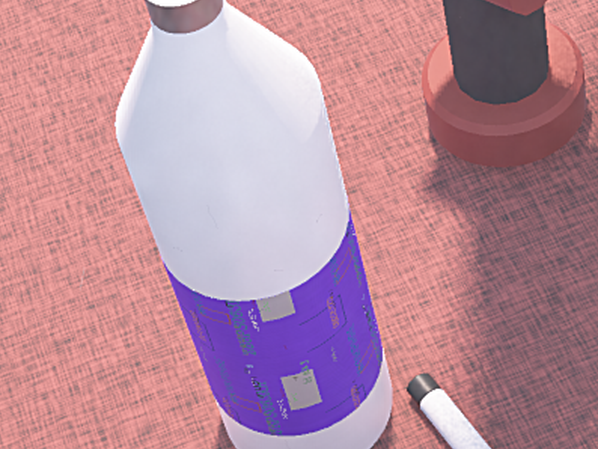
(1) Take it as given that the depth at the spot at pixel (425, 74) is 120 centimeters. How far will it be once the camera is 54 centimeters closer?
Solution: 66 centimeters
